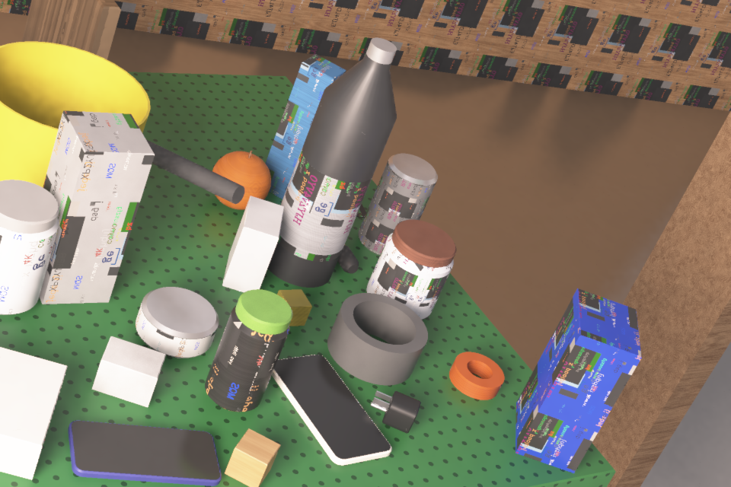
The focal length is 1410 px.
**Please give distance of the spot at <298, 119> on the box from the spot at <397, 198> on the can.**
0.16 meters

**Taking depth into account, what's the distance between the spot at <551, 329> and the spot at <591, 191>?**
0.81 meters

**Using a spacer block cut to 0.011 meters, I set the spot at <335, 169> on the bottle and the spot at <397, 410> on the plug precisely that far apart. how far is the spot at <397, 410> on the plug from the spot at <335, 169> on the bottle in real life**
About 0.28 meters, going by the photo. Is 0.011 meters a typo?

